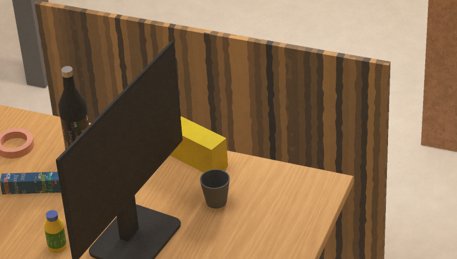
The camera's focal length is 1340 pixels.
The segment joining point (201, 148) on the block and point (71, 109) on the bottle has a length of 0.37 m.
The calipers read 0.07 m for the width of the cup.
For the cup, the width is 0.07 m.
